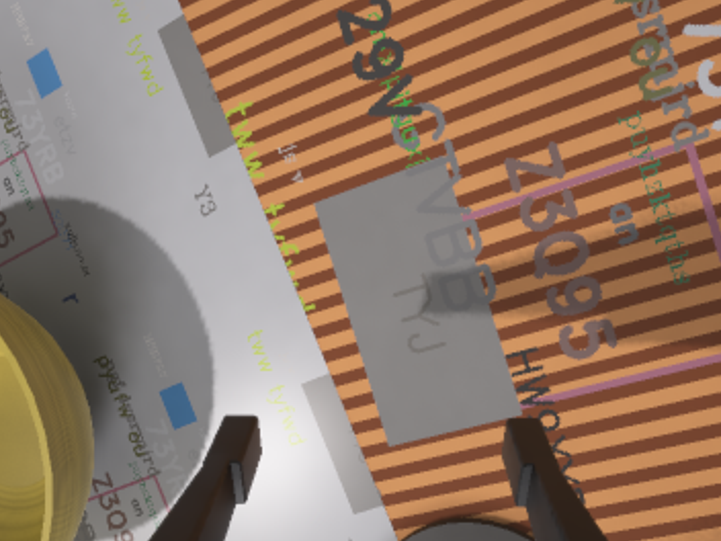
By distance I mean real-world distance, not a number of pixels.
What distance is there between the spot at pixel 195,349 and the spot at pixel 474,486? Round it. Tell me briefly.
Roughly 5 inches in a straight line.
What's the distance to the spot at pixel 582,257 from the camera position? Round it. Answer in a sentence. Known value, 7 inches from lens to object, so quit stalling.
The camera is 7 inches from the spot at pixel 582,257.
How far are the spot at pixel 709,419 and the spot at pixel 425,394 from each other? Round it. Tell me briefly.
4 inches
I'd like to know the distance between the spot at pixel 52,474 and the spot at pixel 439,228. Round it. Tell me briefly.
Straight line: 6 inches.
